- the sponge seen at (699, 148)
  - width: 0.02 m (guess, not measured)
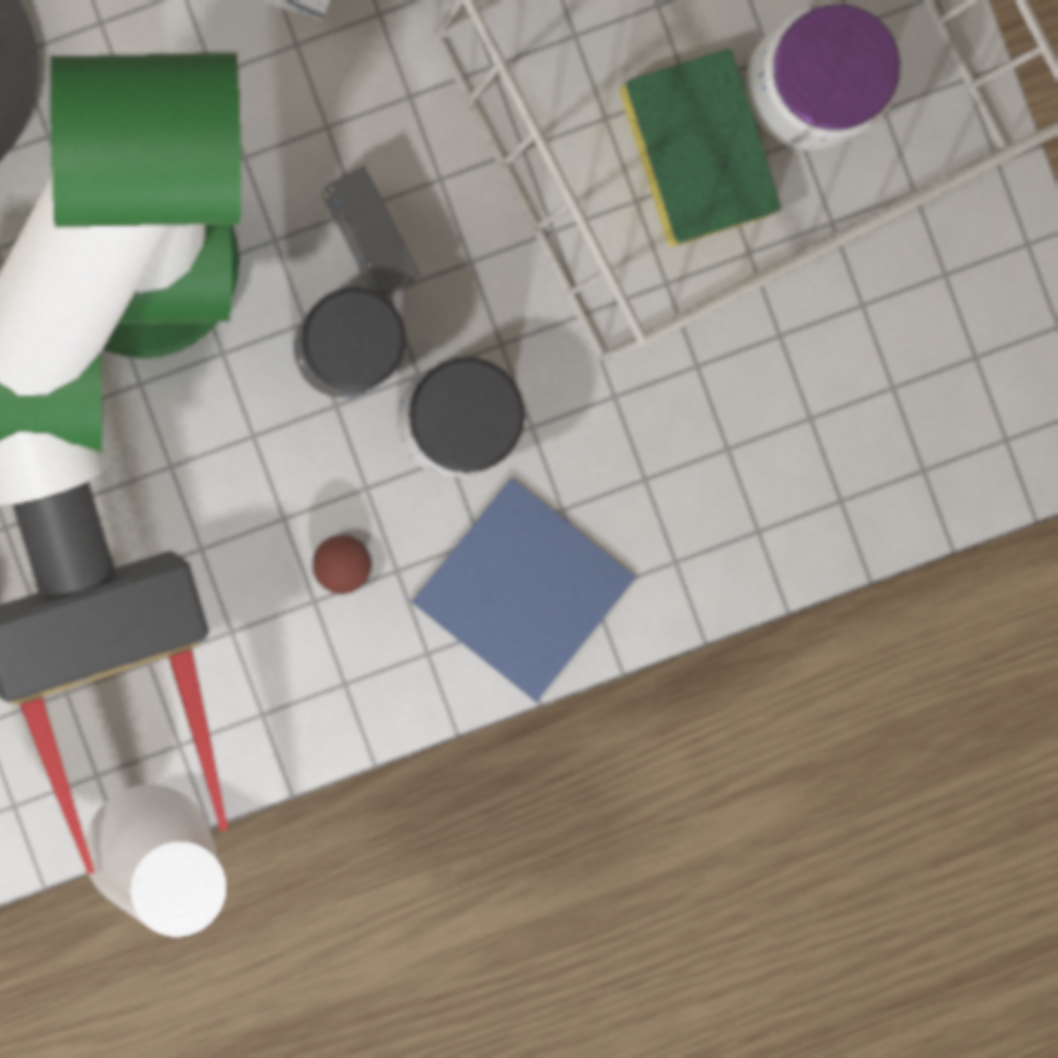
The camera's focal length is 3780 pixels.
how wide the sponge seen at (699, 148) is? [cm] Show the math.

Depth ~ 245.5 cm
Opposite edges: (644, 165), (758, 129)
Apparent size = sqrt((758 - 644)**2 + (165 - 129)**2) = 120 px
Physical size = depth * apparent size / focal length = 245.5 * 120 / 3780 = 7.8 cm
